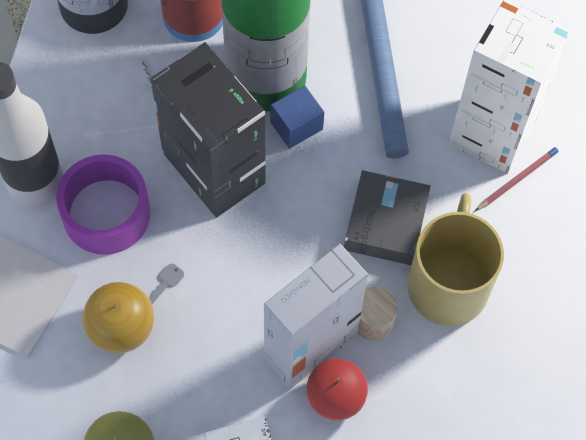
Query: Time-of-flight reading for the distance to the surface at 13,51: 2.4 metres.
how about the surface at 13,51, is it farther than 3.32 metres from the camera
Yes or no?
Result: No.
